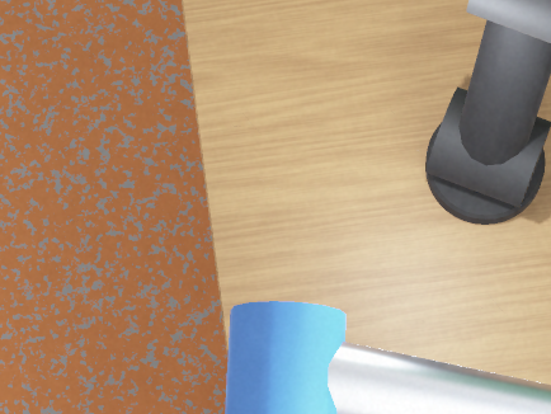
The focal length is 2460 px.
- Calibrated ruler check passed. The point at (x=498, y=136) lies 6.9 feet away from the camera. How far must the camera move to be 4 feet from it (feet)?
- 2.9 feet
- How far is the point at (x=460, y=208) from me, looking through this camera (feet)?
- 7.3 feet
